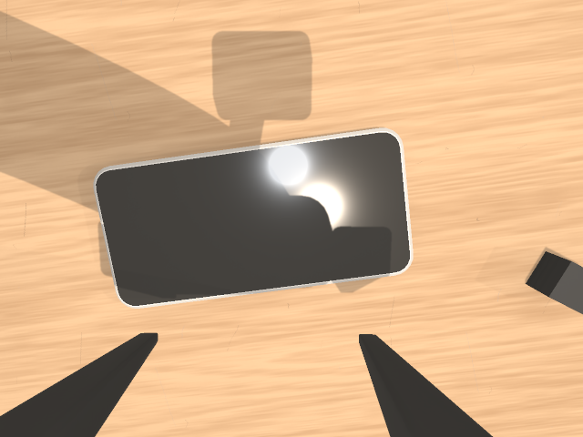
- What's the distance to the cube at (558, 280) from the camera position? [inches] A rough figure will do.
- about 7 inches
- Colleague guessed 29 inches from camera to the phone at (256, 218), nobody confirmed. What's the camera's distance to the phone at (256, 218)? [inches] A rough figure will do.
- about 7 inches
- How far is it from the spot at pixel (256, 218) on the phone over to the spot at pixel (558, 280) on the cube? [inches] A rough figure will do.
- about 5 inches
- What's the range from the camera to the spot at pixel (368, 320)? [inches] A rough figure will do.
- about 8 inches
